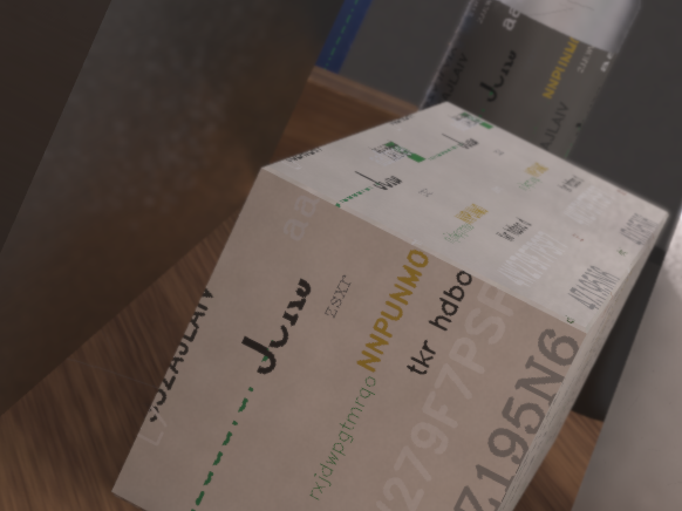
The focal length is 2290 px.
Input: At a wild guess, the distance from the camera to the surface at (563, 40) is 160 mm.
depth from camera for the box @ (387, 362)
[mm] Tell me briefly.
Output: The scene depth at the box @ (387, 362) is 450 mm.
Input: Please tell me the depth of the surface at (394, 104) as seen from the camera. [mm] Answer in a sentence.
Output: The surface at (394, 104) has a depth from the camera of 853 mm.
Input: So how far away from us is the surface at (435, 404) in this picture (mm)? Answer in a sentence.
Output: The camera sees the surface at (435, 404) at a depth of 449 mm.
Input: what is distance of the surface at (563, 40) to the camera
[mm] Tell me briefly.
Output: The surface at (563, 40) is at a depth of 742 mm.
